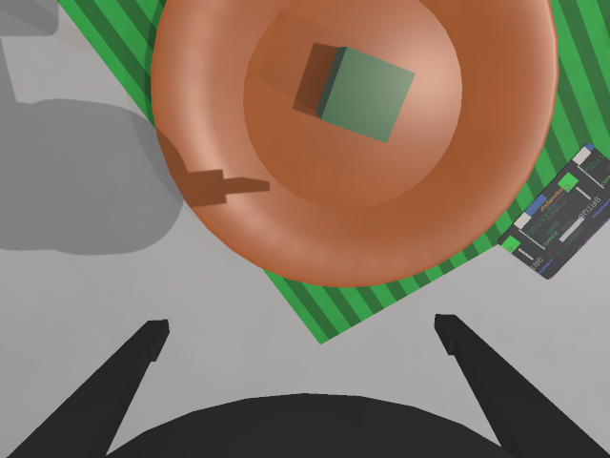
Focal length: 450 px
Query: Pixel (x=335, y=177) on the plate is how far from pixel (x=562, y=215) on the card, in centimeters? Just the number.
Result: 16.1
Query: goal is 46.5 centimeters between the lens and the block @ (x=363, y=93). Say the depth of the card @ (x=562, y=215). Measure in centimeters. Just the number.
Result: 31.1
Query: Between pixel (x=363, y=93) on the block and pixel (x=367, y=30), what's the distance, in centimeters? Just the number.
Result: 5
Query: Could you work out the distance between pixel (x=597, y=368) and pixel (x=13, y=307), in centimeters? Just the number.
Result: 44.4
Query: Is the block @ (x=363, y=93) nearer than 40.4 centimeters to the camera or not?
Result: Yes
